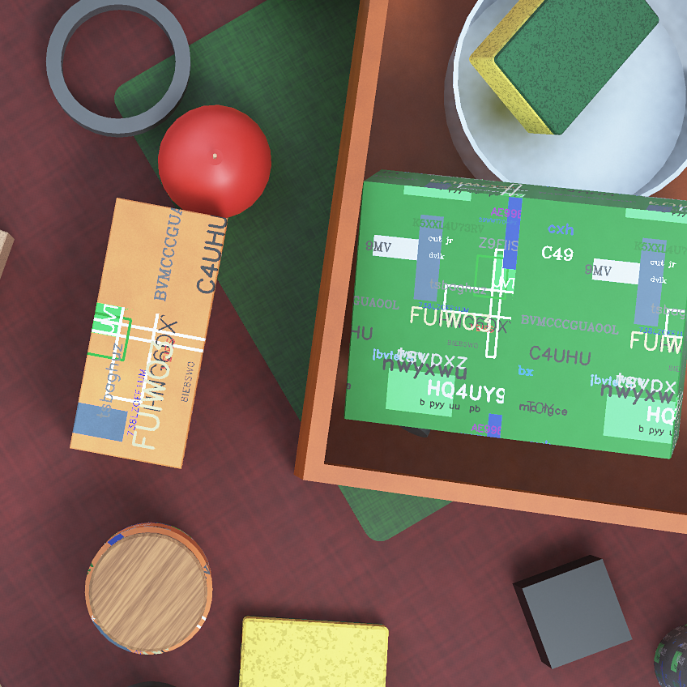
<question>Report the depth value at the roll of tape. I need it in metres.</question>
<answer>1.8</answer>
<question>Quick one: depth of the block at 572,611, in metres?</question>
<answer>1.76</answer>
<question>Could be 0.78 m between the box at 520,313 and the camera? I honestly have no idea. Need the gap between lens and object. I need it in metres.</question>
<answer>1.64</answer>
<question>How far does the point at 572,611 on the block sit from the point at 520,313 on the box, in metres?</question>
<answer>0.23</answer>
